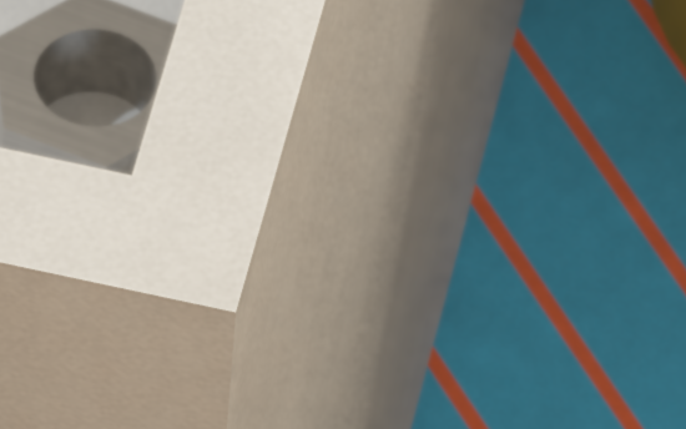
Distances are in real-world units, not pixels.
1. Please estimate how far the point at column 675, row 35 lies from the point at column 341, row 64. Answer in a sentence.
As the crow flies, the point at column 675, row 35 to the point at column 341, row 64 is 9.8 inches.
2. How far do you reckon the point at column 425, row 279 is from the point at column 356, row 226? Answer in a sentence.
The vector from the point at column 425, row 279 to the point at column 356, row 226 has a length of 4.8 inches.
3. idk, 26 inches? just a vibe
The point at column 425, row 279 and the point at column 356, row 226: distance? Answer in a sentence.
In the real scene, the point at column 425, row 279 and the point at column 356, row 226 are separated by 4.8 inches, point to point.
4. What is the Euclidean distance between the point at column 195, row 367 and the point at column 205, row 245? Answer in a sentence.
A string stretched from the point at column 195, row 367 to the point at column 205, row 245 would measure 0.5 inches.
